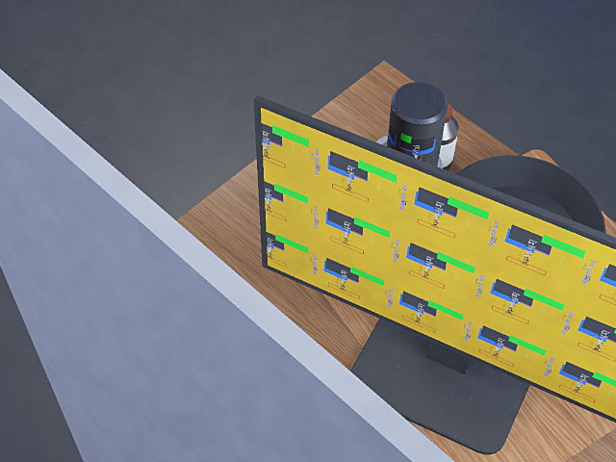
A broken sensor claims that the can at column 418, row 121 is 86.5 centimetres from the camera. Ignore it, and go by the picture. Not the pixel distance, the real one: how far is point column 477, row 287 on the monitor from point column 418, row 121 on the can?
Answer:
20.2 centimetres
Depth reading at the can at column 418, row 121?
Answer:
122.7 centimetres
